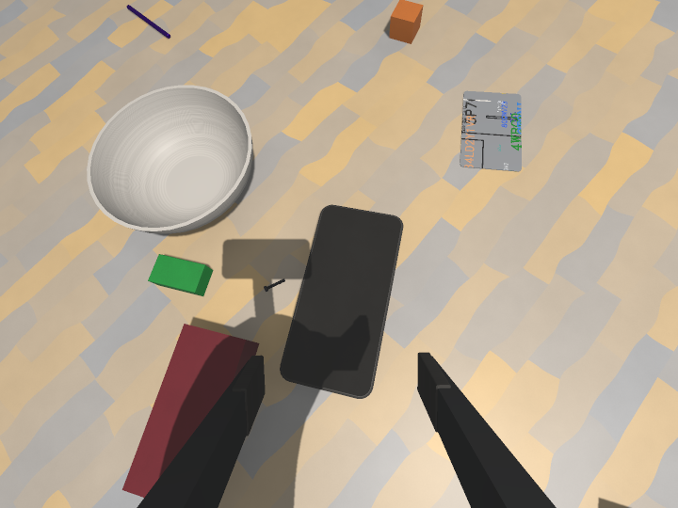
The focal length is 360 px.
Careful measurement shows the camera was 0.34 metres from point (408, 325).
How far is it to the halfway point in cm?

17 cm

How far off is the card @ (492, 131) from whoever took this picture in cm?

39.8 cm

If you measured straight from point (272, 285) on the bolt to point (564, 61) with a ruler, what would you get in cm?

42.1 cm

